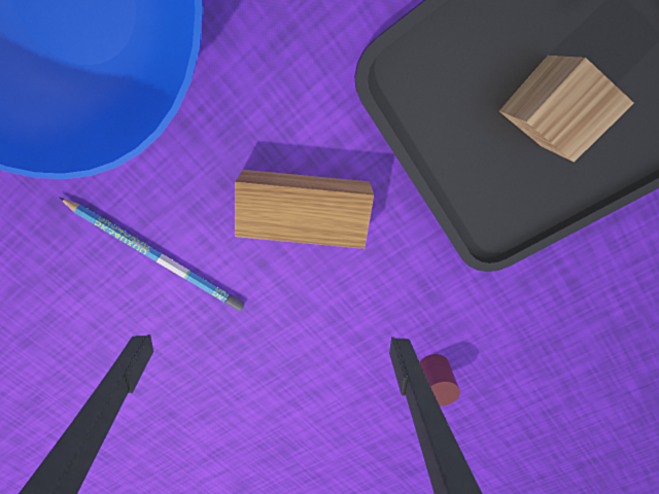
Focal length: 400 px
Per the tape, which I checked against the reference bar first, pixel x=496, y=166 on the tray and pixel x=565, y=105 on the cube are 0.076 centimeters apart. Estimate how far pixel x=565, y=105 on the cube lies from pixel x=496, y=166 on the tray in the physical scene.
It looks closer to 5.6 centimeters, so I'd double-check that 0.076 centimeters.
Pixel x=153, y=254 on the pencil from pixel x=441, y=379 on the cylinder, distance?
22.8 centimeters or so.
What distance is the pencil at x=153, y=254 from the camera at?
It's roughly 27.7 centimeters from the lens.
